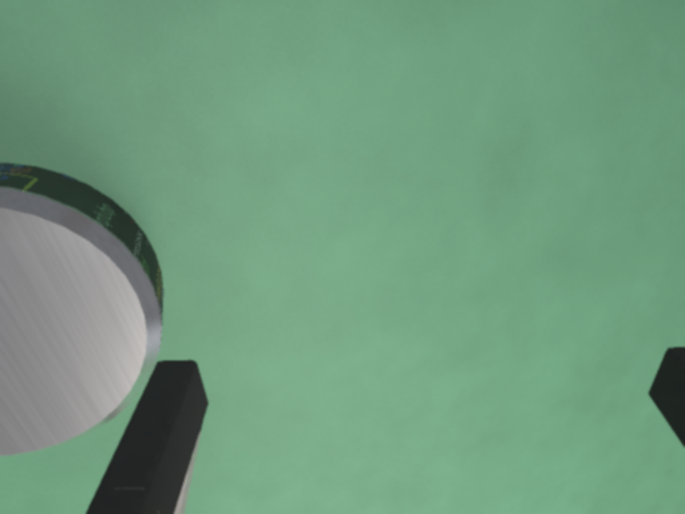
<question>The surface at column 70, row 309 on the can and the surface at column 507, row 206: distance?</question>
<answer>approx. 0.169 m</answer>
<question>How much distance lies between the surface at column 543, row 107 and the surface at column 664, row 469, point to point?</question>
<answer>approx. 0.286 m</answer>
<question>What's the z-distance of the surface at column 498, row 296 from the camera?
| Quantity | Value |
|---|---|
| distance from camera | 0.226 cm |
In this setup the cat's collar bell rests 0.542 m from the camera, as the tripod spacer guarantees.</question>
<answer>It looks closer to 0.226 m, so I'd double-check that 0.226 cm.</answer>
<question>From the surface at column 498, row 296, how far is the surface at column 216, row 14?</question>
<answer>approx. 0.165 m</answer>
